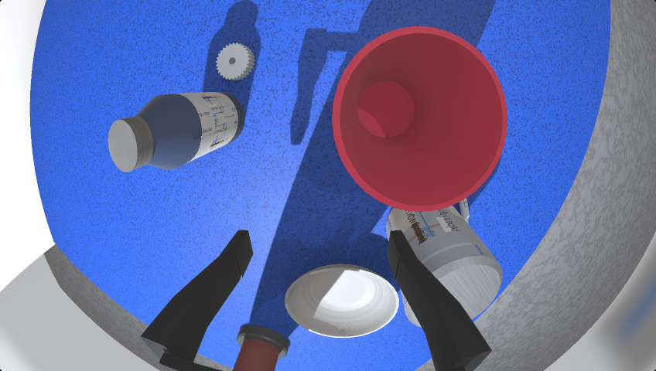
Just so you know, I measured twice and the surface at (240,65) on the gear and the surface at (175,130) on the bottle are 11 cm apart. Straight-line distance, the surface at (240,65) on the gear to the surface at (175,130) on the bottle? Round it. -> 11 cm
